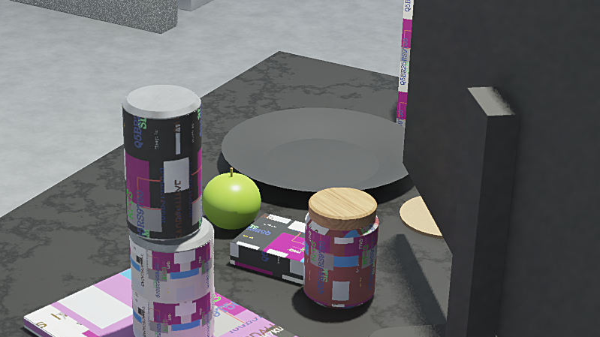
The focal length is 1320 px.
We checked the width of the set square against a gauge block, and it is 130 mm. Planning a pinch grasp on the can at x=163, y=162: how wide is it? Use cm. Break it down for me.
Distance: about 111.2 cm
Endpoints: (124, 164), (201, 163)
Size in pixels = sqrt((201 - 124)^2 + (164 - 163)^2) = 77 px
Real size = distance * size in pixels / focal length = 111.2 * 77 / 1320 = 6.5 cm
